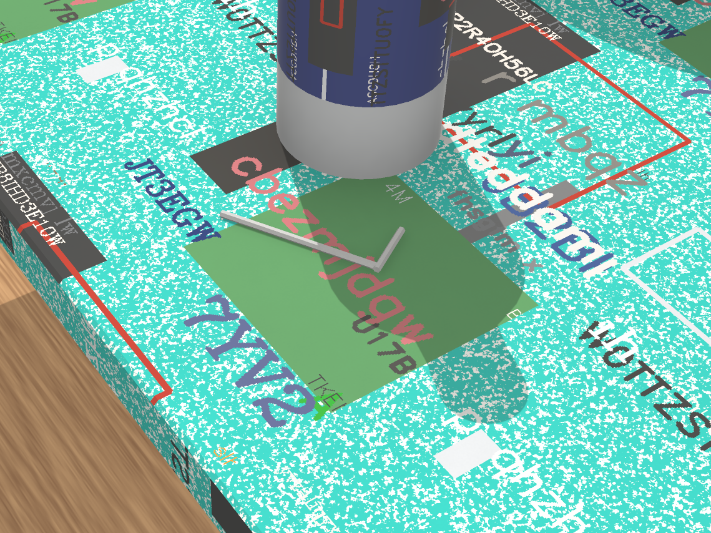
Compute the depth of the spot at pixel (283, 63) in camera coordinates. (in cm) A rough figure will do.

60 cm.

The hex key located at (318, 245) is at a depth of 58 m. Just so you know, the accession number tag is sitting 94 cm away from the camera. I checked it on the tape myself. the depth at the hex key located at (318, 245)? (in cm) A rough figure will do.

That 58 m doesn't fit this picture. I'd estimate 58 cm.

